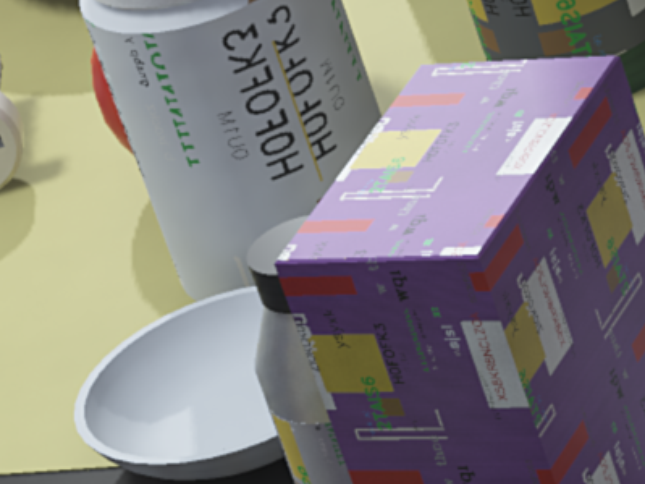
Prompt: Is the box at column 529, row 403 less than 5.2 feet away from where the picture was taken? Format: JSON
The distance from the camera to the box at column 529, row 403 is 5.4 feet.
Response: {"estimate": false}

